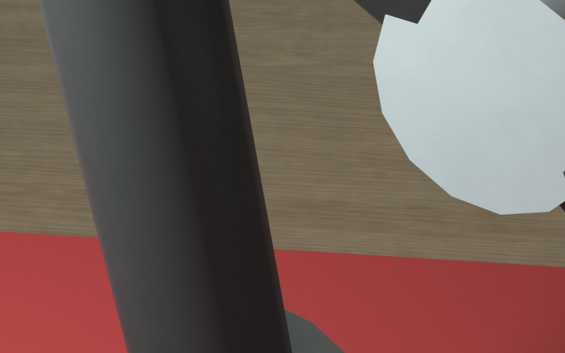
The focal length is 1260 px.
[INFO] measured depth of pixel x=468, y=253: 2.224 m
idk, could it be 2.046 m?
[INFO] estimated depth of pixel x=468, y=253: 2.224 m
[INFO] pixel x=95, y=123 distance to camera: 0.558 m
